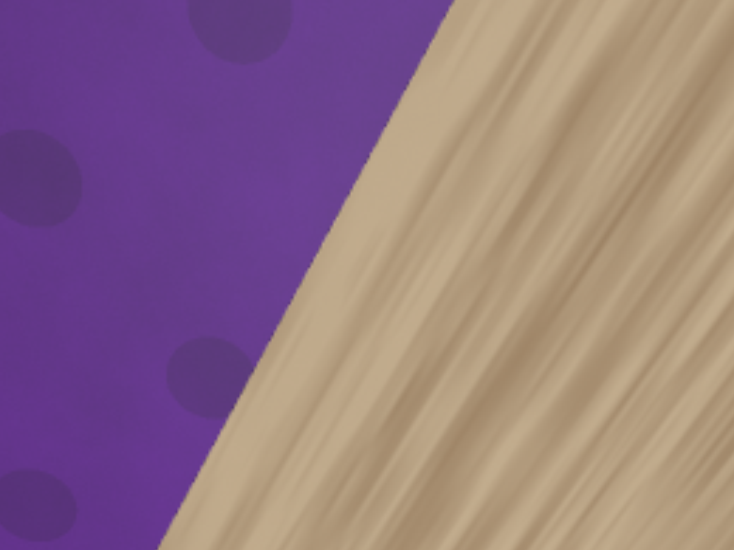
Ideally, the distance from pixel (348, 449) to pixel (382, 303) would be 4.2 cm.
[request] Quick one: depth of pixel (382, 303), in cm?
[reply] 19.4 cm
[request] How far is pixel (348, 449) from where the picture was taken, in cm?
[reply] 20.4 cm
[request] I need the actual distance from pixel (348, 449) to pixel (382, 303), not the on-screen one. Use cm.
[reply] 3.6 cm
